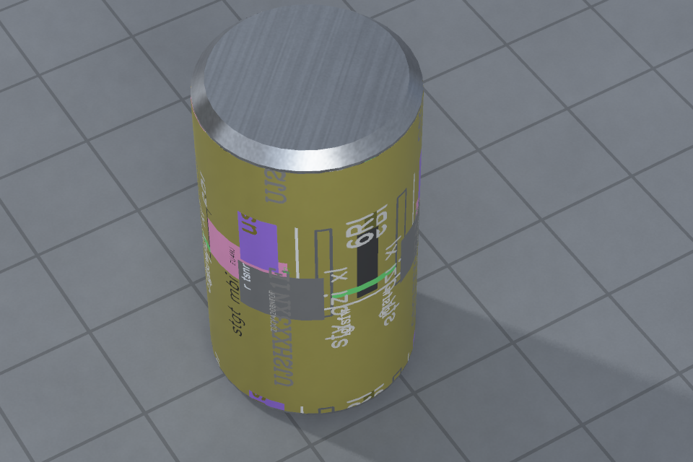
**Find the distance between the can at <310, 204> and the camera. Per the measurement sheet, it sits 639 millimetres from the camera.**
The camera is separated from the can at <310, 204> by 639 millimetres.

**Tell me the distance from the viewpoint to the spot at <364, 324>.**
The distance from the camera to the spot at <364, 324> is 692 millimetres.

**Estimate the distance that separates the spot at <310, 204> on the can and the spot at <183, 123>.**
The 3D distance between the spot at <310, 204> on the can and the spot at <183, 123> comes to 191 millimetres.

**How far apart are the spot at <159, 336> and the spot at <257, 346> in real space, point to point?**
Measured in 3D, the distance from the spot at <159, 336> to the spot at <257, 346> is 62 millimetres.

